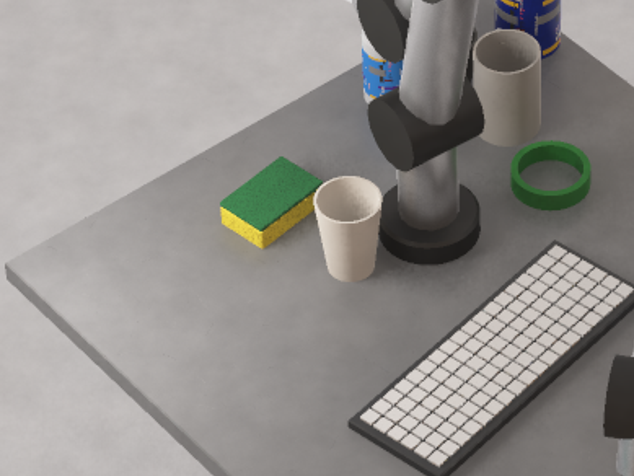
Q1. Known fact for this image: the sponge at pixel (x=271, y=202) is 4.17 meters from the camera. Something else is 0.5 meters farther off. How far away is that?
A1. 4.67 meters

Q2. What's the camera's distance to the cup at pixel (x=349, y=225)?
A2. 4.04 meters

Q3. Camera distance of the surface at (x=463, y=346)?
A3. 4.02 meters

